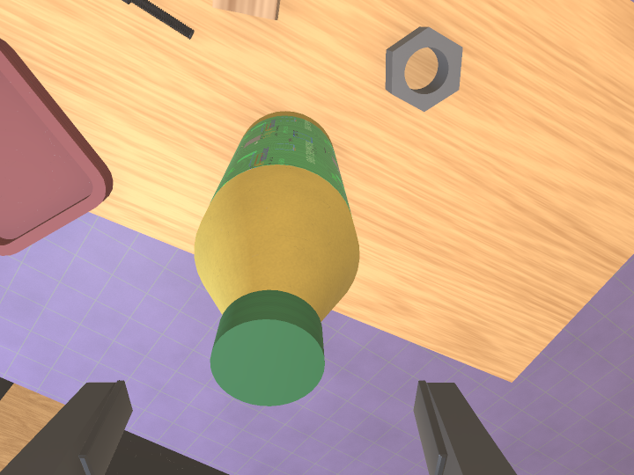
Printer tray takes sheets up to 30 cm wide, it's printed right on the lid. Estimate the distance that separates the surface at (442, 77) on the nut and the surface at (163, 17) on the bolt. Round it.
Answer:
16 cm
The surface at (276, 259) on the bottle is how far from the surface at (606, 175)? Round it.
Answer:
27 cm
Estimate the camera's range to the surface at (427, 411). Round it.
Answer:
10 cm
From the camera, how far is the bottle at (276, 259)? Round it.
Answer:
13 cm
